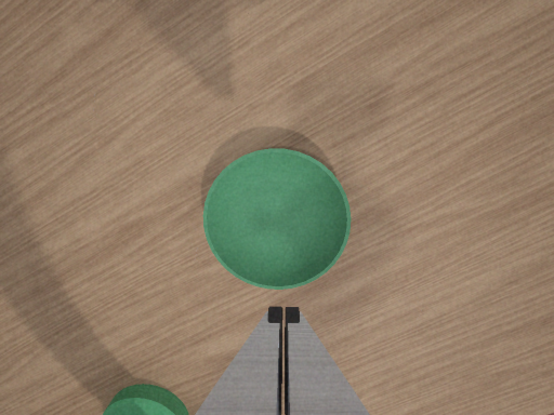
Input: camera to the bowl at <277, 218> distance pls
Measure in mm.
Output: About 265 mm
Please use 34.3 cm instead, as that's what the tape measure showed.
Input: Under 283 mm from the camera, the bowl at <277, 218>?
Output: No
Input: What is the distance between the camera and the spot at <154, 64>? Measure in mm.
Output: About 312 mm
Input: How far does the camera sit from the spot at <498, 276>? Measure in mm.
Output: About 354 mm
